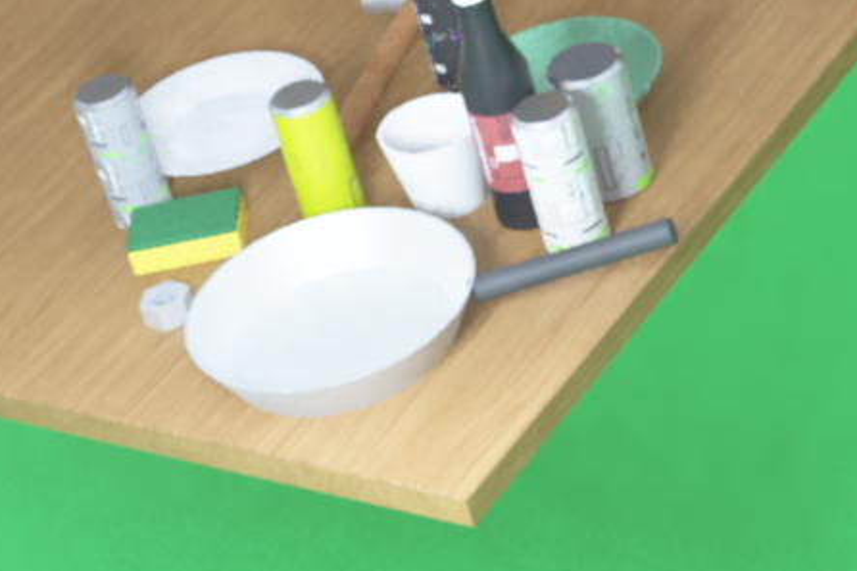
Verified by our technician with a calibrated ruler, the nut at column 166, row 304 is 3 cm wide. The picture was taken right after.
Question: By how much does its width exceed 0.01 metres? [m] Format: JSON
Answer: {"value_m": 0.02}

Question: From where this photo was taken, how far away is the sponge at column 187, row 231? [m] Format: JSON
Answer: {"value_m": 2.19}

